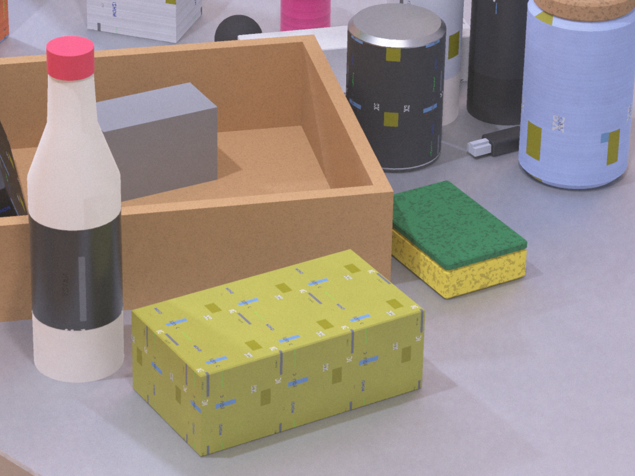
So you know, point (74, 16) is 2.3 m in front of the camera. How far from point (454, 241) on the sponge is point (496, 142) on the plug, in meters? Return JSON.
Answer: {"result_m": 0.19}
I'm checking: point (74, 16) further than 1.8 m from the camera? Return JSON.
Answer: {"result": true}
